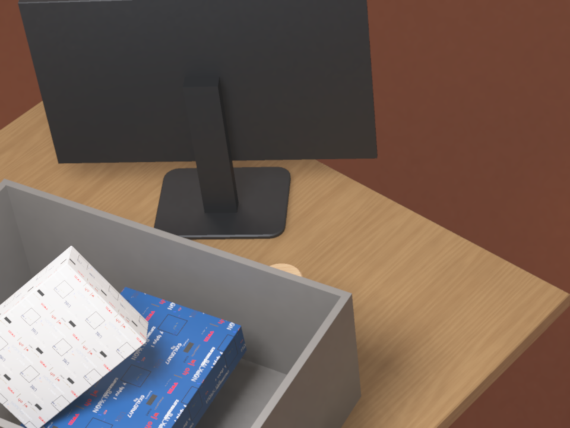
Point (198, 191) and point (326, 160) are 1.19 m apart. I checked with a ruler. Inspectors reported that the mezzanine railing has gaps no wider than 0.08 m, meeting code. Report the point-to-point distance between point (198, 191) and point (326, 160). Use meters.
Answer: 1.19 m
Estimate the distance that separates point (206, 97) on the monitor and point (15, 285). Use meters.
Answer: 0.43 m
